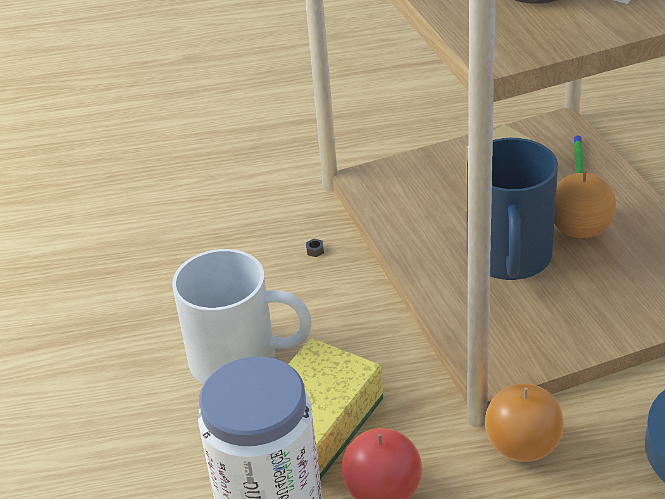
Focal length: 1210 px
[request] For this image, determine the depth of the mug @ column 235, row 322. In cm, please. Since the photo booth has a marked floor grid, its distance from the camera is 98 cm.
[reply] 98 cm
